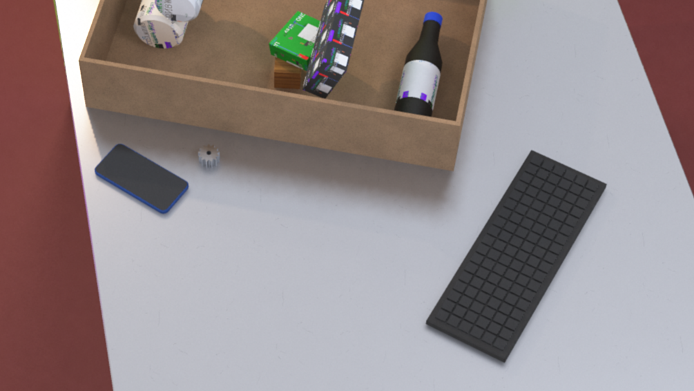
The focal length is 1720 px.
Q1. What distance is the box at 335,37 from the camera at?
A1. ~263cm

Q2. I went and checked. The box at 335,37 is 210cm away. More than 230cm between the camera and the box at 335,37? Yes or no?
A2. no

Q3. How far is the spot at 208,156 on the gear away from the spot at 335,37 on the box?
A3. ~22cm

